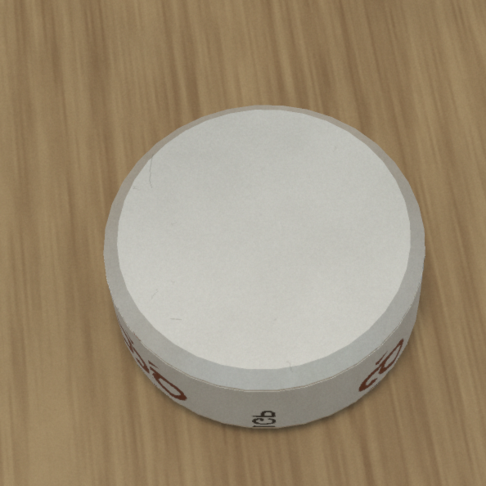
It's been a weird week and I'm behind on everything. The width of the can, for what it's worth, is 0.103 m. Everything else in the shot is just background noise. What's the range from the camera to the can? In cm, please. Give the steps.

Real span ≈ 10.3 cm (given)
Endpoints: (105, 266), (423, 266)
Apparent span = 423 - 105 = 318 px
Focal length ≈ 1580 px
Distance = focal length · real span / apparent span = 1580 · 10.3 / 318 = 51.2 cm
